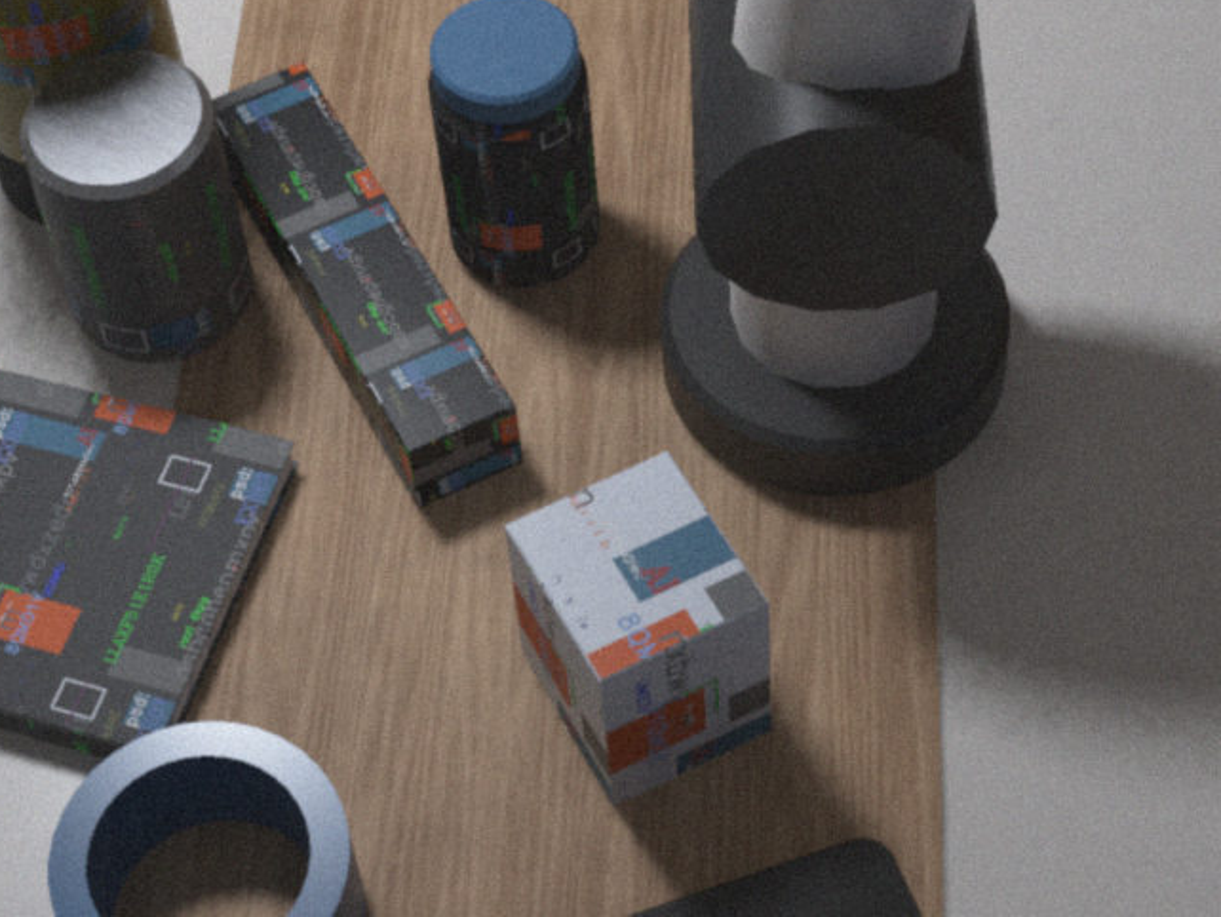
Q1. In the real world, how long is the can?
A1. ~125mm

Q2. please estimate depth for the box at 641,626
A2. ~955mm

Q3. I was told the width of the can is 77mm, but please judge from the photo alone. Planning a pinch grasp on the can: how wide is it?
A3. ~71mm

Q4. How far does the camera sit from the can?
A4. ~1076mm

